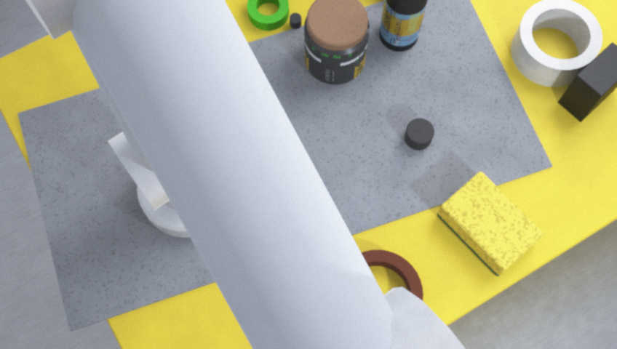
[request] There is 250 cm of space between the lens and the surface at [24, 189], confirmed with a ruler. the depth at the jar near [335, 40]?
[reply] 123.6 cm
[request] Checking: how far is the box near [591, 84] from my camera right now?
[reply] 125.1 cm
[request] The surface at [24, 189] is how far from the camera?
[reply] 250 cm
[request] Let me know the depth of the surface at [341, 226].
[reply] 47.8 cm
